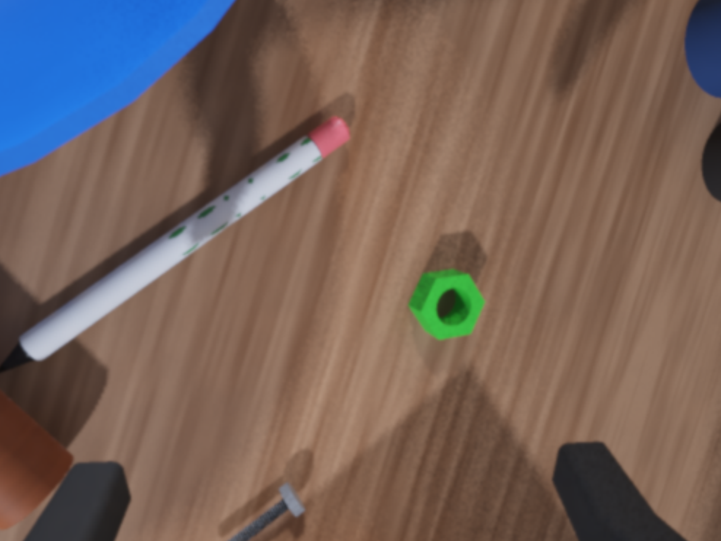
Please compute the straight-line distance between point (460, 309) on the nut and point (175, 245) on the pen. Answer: 9 centimetres
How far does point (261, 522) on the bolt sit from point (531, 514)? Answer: 10.2 centimetres
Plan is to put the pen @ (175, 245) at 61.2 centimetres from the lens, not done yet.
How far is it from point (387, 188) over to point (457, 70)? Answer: 4.3 centimetres
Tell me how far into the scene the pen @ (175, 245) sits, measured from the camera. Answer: 14.3 centimetres
